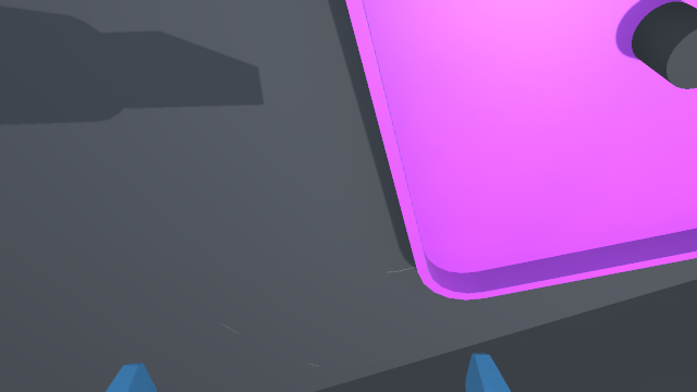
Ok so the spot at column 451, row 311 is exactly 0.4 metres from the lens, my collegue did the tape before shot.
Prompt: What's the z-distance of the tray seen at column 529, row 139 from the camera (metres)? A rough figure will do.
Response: Approx. 0.29 metres.

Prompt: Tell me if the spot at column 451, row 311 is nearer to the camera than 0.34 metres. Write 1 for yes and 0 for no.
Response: 0

